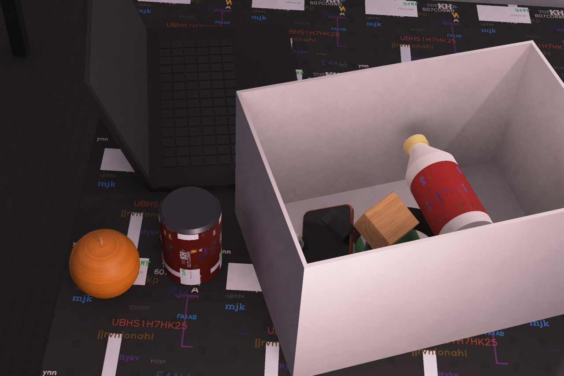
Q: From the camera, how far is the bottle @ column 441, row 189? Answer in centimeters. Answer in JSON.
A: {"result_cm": 105.6}
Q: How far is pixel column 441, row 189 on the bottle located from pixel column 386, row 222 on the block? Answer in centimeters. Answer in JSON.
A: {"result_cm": 7.9}
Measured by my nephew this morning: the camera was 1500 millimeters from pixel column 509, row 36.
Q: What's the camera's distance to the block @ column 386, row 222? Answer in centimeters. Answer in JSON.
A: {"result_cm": 103.2}
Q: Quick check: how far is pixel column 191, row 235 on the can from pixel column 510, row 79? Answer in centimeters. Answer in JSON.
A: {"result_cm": 45.6}
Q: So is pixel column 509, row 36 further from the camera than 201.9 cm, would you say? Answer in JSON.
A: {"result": false}
